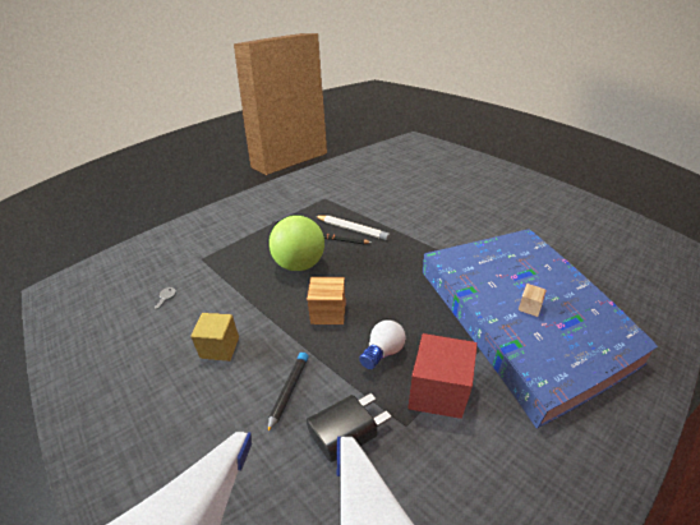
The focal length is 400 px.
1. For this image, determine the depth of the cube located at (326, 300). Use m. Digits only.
0.399
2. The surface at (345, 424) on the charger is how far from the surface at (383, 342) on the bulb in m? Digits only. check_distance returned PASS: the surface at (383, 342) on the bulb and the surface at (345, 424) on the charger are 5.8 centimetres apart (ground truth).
0.058
